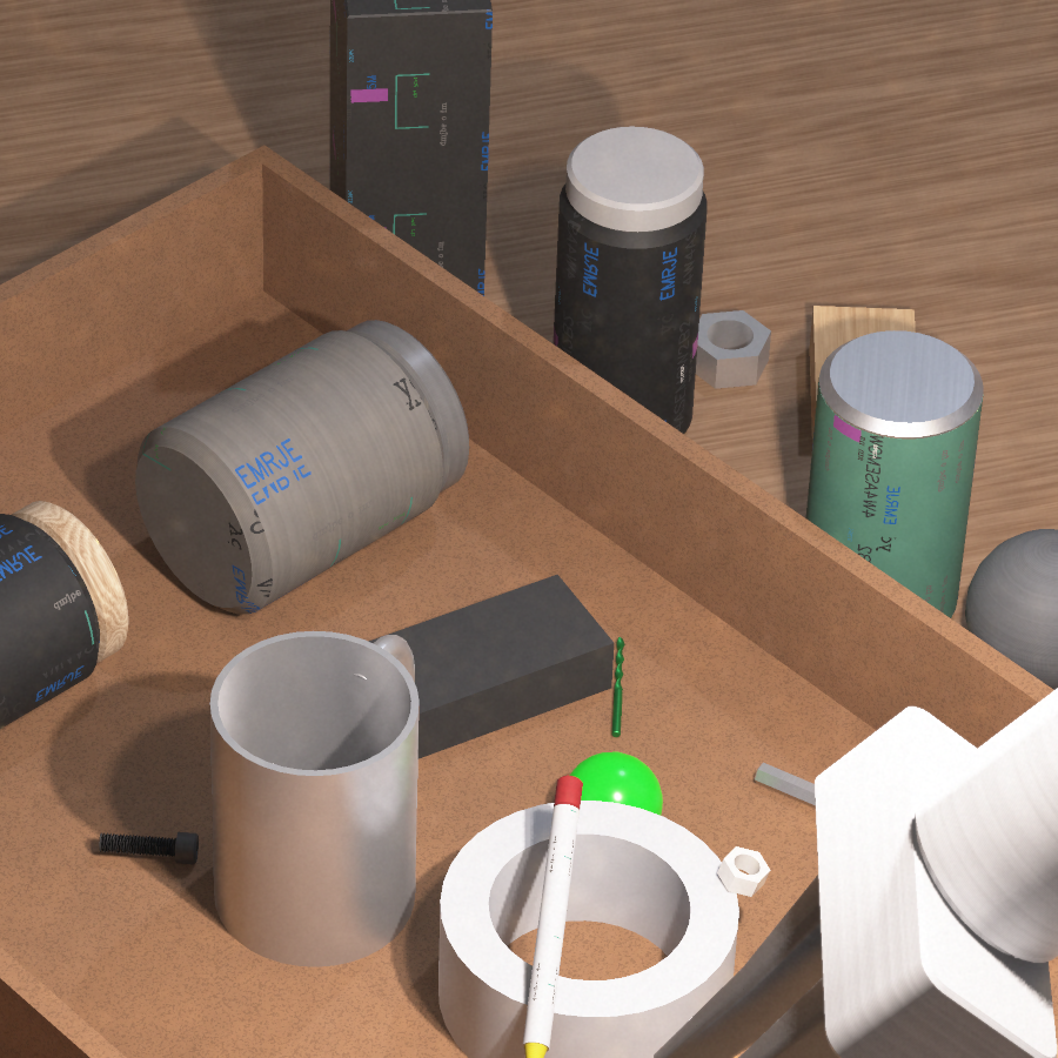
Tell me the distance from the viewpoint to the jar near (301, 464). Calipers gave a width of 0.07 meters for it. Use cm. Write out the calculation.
Real size = 7.0 cm (given)
Edges: (250, 376), (355, 551)
Size in pixels = √((355 − 250)² + (551 − 376)²) = 204 px
Focal length ≈ 4650 px
Distance from the camera = focal length × real size / size in pixels = 4650 × 7.0 / 204 = 159.6 cm
